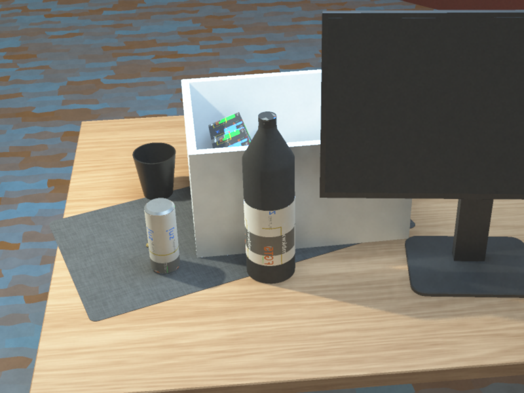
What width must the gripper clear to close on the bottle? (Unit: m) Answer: ~0.08 m
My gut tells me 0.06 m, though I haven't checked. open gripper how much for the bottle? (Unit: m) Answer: ~0.08 m
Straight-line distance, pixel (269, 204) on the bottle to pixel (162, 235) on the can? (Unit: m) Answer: ~0.21 m
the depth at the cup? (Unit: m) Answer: ~1.73 m
